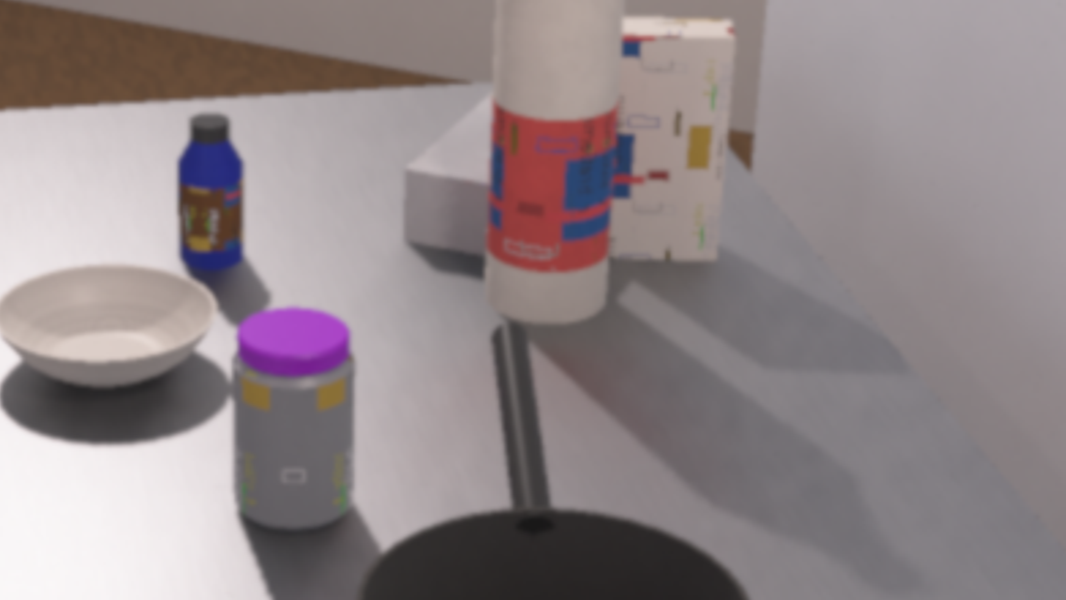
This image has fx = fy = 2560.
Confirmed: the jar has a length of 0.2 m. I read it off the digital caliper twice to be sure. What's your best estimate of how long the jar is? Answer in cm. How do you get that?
Actual size ≈ 20.0 cm, as given
So the length is 20.0 cm.
